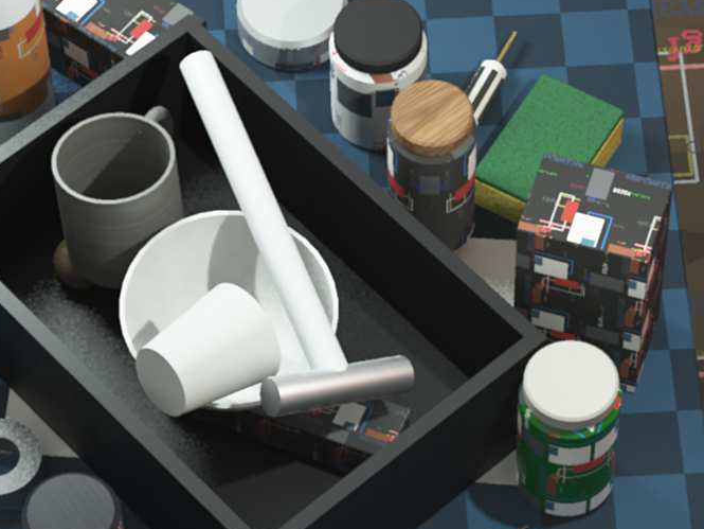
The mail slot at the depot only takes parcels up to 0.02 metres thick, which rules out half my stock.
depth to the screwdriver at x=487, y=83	2.61 metres
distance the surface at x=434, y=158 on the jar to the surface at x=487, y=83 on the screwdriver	0.18 metres
